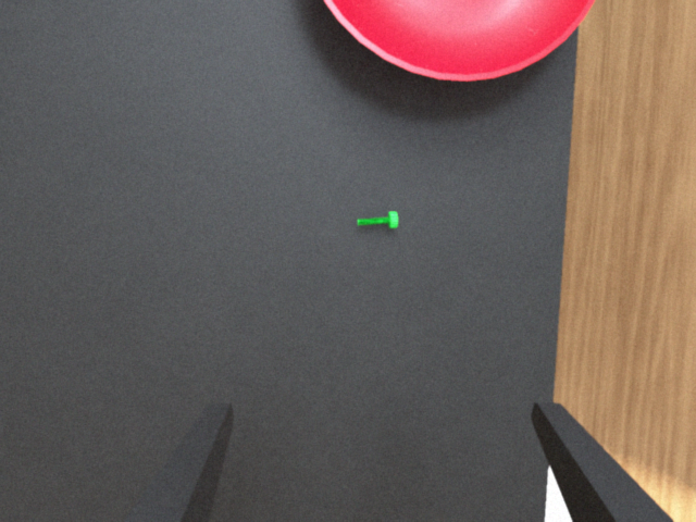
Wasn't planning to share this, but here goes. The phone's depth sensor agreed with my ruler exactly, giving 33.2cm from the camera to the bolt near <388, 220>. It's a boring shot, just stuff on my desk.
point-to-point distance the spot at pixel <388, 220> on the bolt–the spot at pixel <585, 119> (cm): 54.8
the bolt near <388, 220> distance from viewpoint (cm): 33.2
